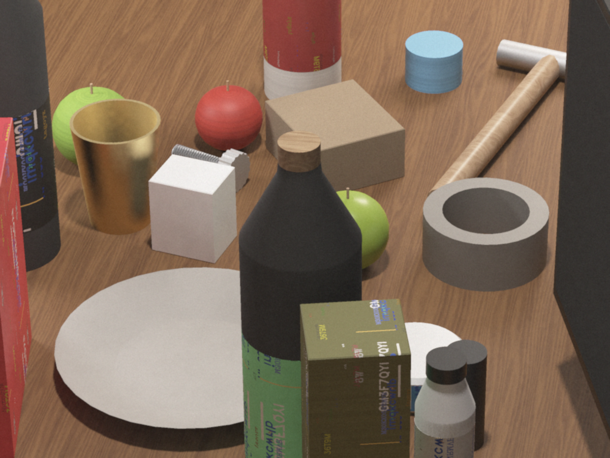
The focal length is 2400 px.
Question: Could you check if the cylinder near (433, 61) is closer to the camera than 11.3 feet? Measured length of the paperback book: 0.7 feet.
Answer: Yes.

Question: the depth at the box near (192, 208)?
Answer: Approximately 6.8 feet.

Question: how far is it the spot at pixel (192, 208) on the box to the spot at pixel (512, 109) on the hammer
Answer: Approximately 1.2 feet.

